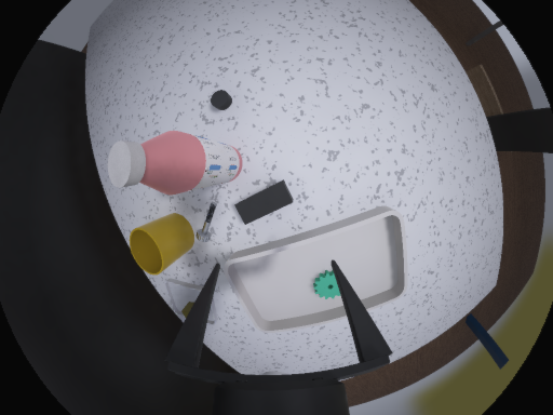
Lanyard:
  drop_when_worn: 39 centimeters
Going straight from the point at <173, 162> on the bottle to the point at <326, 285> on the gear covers 26.7 centimeters.
